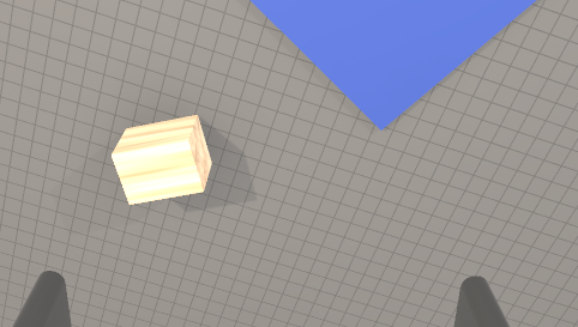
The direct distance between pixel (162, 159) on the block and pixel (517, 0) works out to 17.2 centimeters.
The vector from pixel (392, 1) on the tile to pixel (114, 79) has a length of 13.5 centimeters.
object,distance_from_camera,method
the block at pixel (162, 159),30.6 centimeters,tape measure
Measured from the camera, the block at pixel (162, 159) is 30.6 centimeters away.
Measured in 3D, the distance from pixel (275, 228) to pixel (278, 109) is 6.3 centimeters.
